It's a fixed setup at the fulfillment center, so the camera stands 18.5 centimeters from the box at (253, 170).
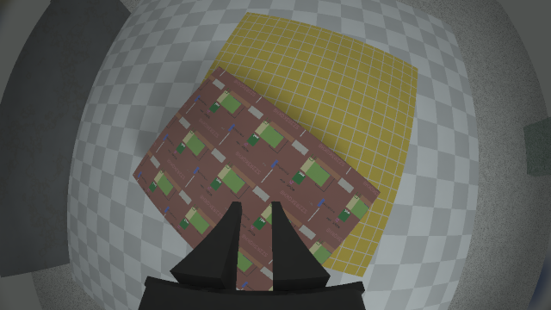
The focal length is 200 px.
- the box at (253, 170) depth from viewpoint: 18.5 centimeters
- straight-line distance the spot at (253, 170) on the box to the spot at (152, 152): 12.2 centimeters
